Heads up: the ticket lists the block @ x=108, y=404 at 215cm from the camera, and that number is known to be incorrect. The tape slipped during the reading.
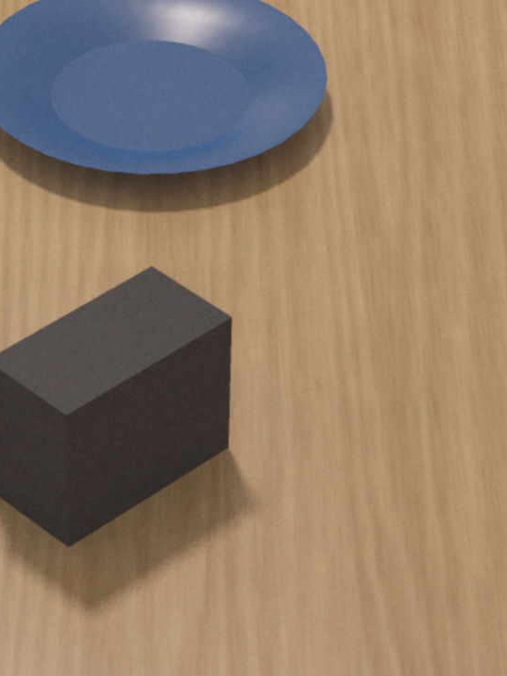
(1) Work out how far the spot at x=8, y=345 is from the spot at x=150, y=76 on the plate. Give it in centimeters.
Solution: about 24 centimetres
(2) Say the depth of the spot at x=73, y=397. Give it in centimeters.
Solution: about 132 centimetres
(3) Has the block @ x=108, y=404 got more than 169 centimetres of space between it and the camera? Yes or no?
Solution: no
